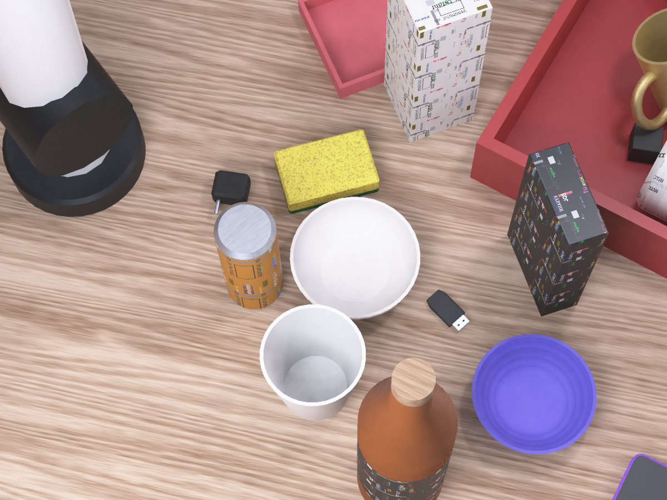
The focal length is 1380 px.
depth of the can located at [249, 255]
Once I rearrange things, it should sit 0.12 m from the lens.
approx. 1.15 m
